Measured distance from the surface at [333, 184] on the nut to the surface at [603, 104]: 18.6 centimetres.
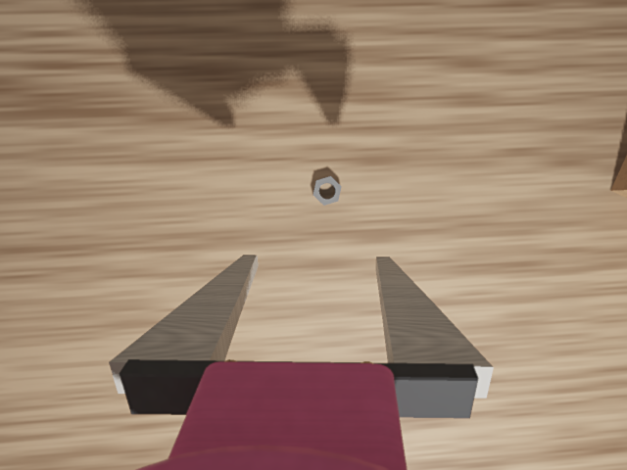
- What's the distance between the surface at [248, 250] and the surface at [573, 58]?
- 24.4 centimetres.
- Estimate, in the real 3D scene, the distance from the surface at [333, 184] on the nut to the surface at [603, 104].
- 18.6 centimetres.
